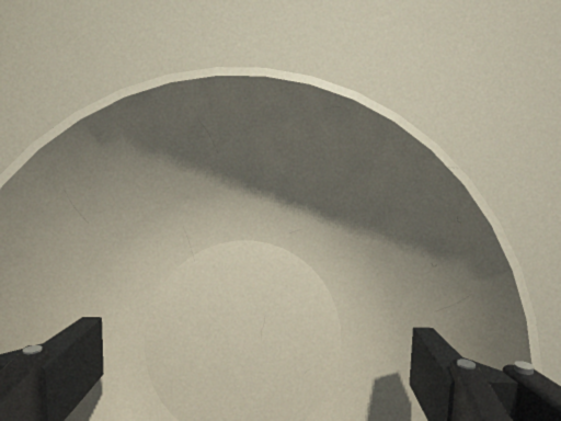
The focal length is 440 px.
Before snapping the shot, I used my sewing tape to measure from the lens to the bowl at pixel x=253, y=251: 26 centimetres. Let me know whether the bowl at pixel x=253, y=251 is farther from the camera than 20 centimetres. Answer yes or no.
Yes

